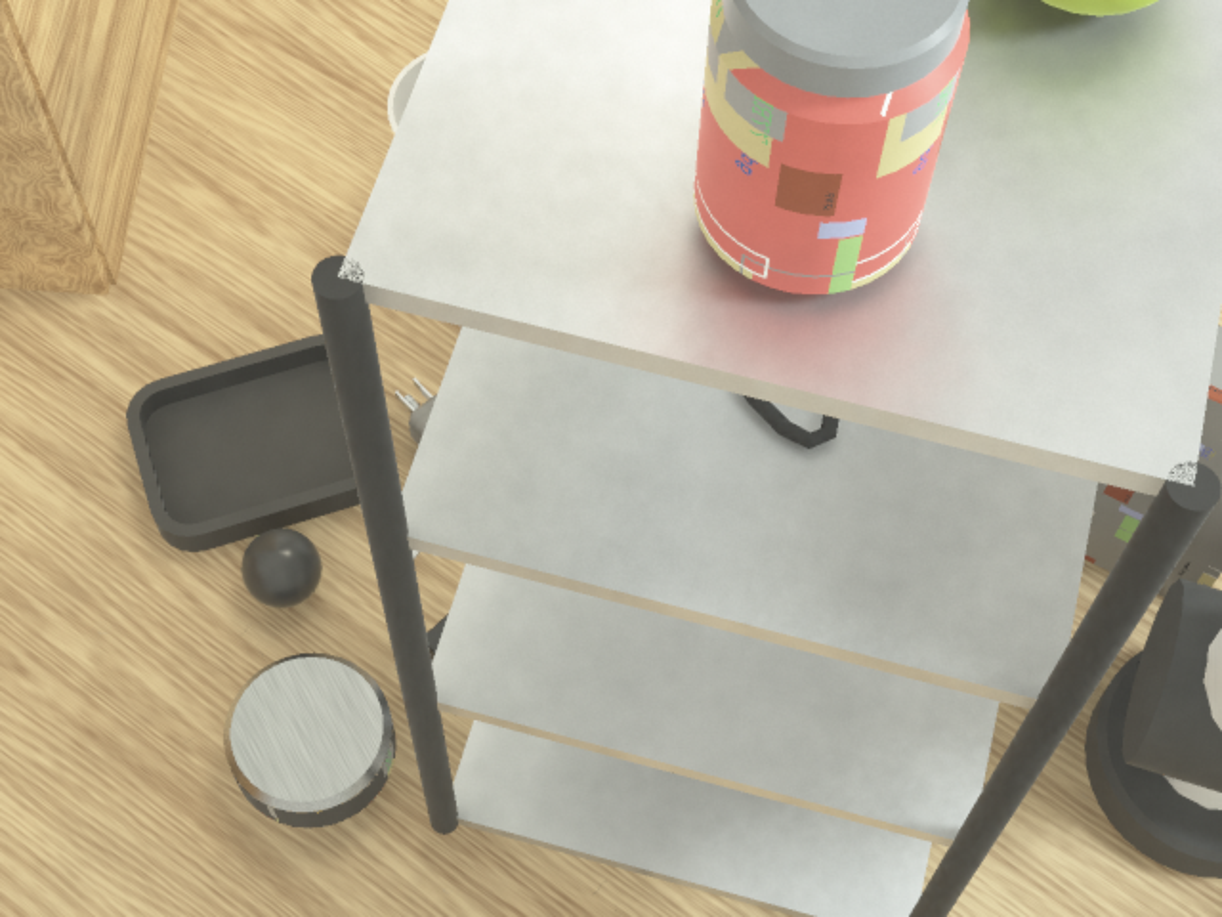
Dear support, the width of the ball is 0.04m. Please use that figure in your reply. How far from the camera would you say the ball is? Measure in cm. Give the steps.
True size ≈ 4.0 cm (from the question)
Opposite edges: (252, 597), (308, 541)
Size in the image = √((308 - 252)² + (597 - 541)²) = 79 px
Focal length ≈ 1960 px
Distance = focal length × true size / size in the image = 1960 × 4.0 / 79 = 99.2 cm
